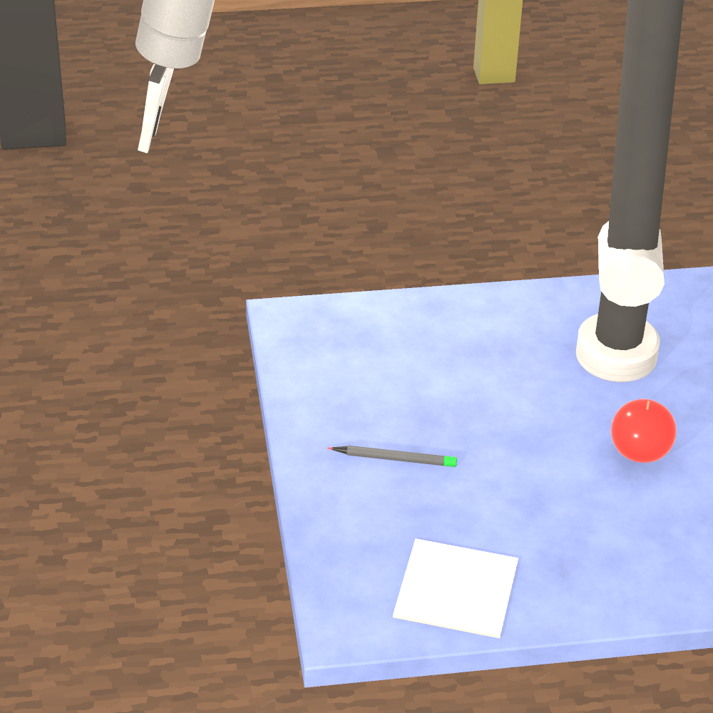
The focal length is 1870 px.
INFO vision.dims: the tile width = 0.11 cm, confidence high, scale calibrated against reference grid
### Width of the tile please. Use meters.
That 0.11 cm doesn't fit this picture. I'd estimate 0.11 metres.

